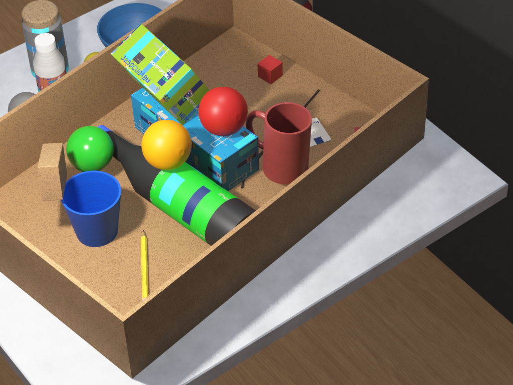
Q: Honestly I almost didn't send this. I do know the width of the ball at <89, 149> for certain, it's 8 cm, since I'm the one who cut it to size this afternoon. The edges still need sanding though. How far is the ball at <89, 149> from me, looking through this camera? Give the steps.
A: Real size ≈ 8.0 cm (from the question)
Opposite edges: (66, 148), (113, 148)
Size in pixels = 113 - 66 = 47 px
Focal length ≈ 1410 px
Depth = focal length · real size / size in pixels = 1410 · 8.0 / 47 = 240.0 cm
